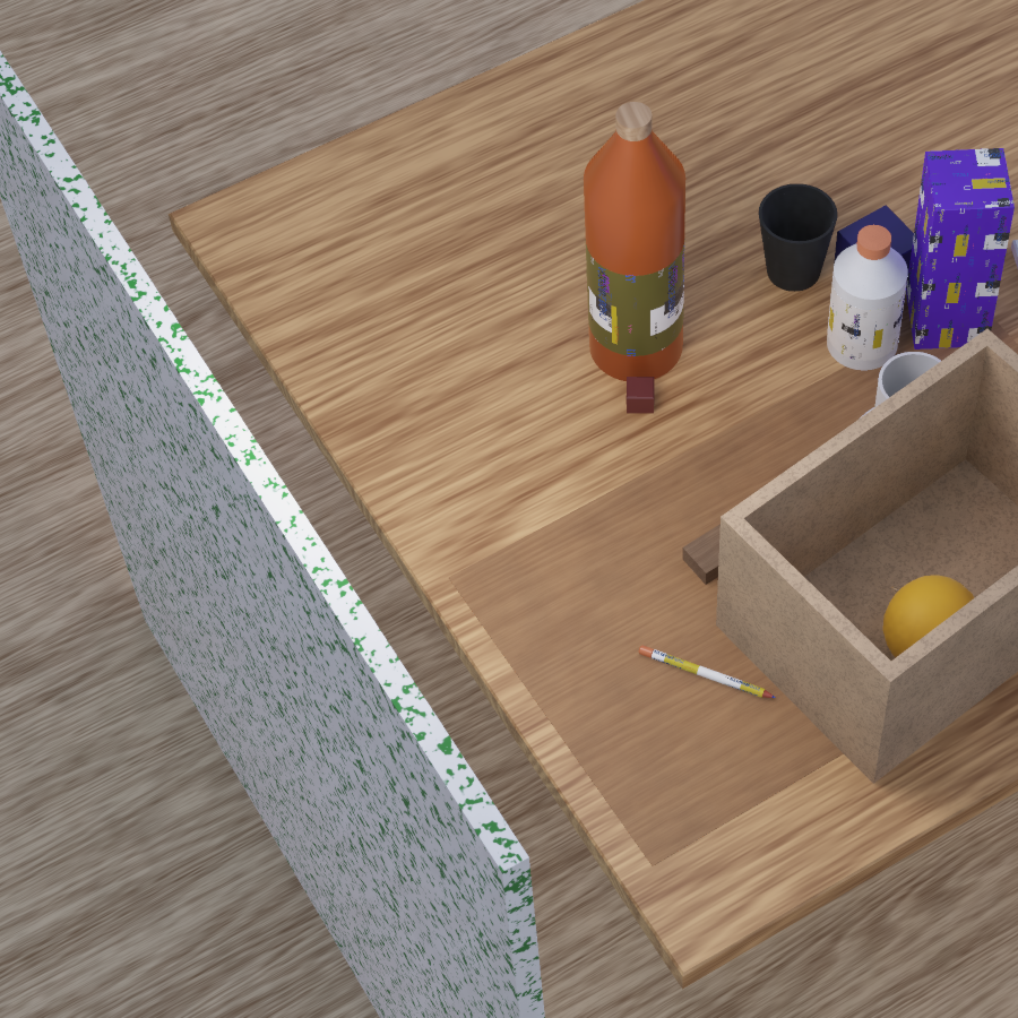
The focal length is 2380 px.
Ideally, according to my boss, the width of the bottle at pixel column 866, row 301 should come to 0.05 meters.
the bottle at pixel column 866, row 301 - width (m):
0.06
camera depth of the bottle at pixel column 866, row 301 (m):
2.13
